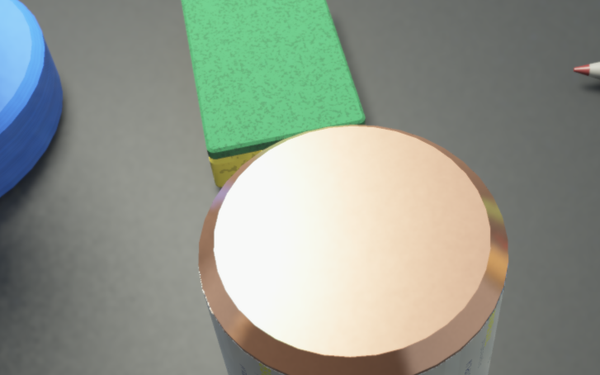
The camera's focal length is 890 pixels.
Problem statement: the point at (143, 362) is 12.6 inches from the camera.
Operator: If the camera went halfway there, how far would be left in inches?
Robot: Going by the figure you gave, it's 6.3 inches.
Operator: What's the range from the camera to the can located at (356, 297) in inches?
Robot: 7.2 inches from the camera.
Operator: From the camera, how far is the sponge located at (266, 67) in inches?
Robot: That's 14.5 inches.
